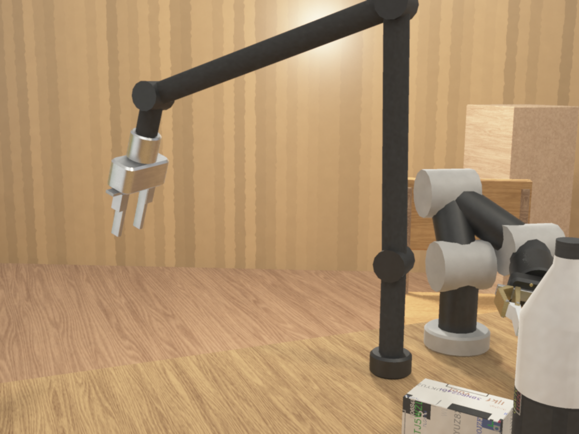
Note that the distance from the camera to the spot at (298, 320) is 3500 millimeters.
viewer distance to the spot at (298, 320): 3500 millimeters
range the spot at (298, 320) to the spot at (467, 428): 2672 millimeters
